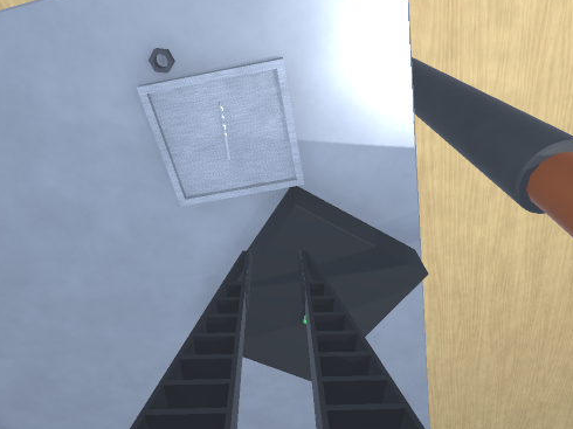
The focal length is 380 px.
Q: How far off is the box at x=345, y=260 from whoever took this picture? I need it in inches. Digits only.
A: 16.7
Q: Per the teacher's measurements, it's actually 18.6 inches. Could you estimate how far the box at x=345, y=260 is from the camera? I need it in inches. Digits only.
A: 18.6
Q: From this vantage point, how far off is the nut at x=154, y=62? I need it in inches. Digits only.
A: 15.4
